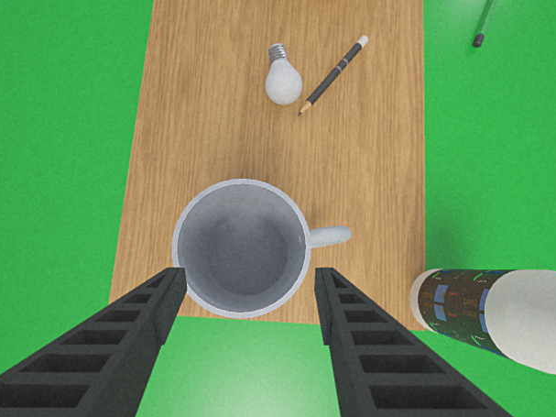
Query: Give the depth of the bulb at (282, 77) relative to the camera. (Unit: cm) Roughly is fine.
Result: approximately 28 cm
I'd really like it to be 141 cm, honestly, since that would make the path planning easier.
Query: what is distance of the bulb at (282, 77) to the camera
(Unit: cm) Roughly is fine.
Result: approximately 28 cm
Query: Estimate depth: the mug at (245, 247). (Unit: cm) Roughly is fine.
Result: approximately 29 cm
